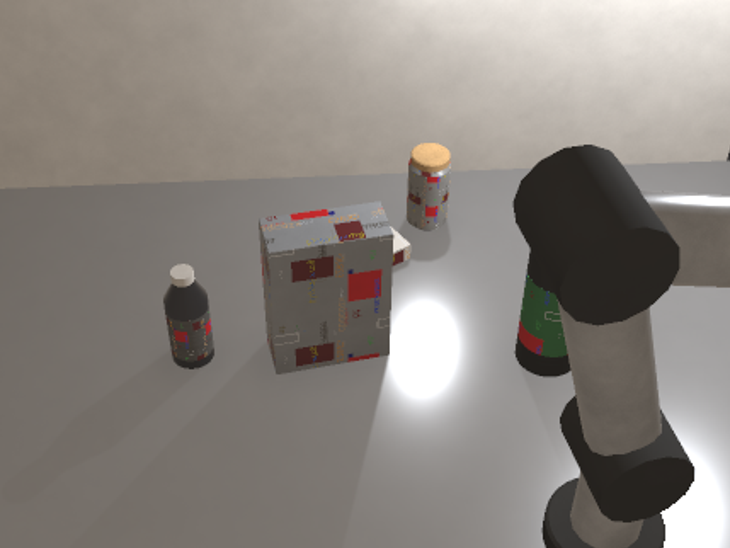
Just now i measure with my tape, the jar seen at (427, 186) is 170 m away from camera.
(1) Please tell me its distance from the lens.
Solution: About 168 cm, going by the photo. Is 170 m a typo?
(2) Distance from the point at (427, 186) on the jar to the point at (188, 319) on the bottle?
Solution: ~44.2 cm.
